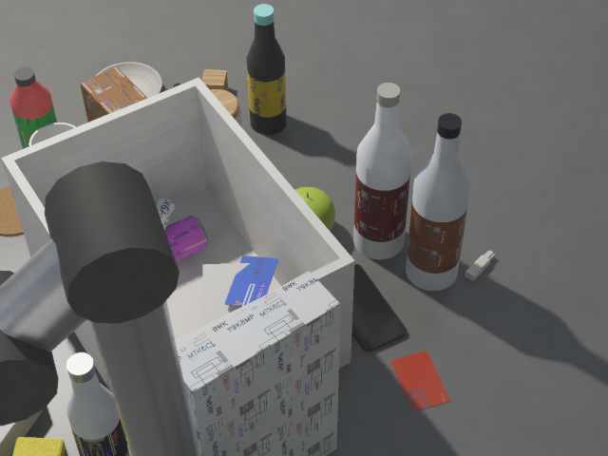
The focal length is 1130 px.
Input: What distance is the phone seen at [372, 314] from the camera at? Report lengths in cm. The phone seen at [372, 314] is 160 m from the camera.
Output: It looks closer to 160.1 cm, so I'd double-check that 160 m.
